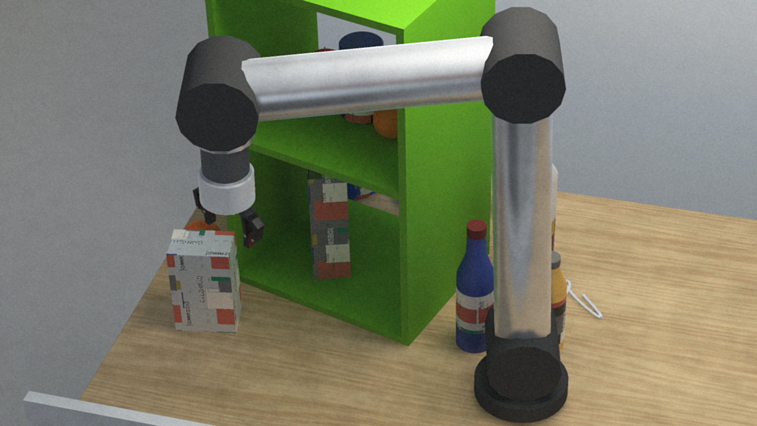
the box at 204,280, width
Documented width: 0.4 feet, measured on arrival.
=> 0.4 feet
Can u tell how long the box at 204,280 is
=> approximately 0.6 feet
